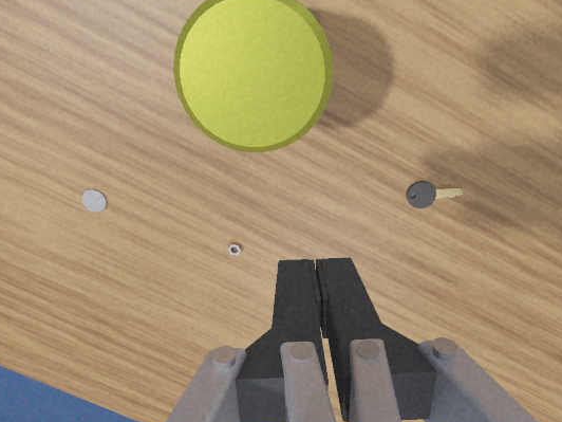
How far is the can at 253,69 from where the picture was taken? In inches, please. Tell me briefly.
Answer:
Approximately 6.9 inches.
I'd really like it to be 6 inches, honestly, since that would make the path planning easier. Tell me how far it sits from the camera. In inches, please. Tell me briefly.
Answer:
Approximately 6.9 inches.
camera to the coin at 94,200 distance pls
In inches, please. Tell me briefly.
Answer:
Maybe 12.9 inches.
